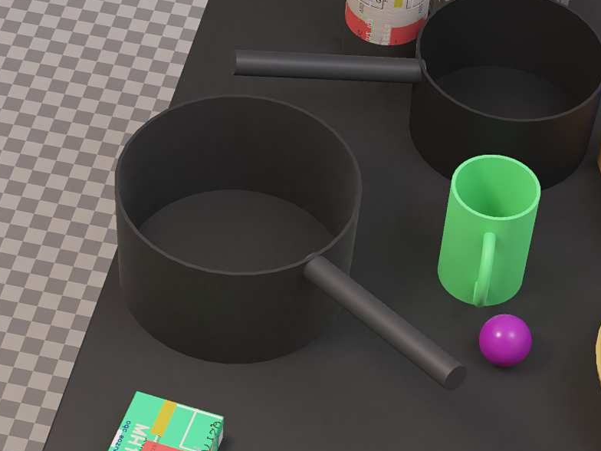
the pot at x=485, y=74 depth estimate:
1.91 meters.
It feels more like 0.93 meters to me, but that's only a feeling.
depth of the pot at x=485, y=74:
1.91 meters.
